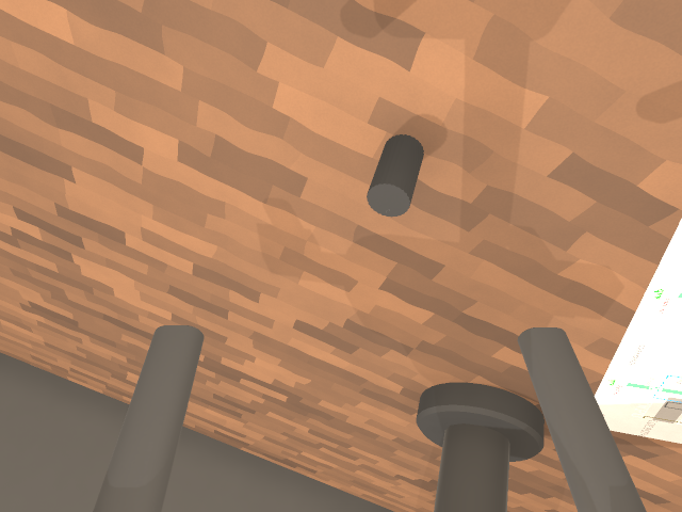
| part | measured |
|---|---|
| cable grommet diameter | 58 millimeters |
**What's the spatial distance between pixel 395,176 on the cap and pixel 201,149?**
They're about 106 millimeters apart.

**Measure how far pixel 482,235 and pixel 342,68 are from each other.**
99 millimeters or so.

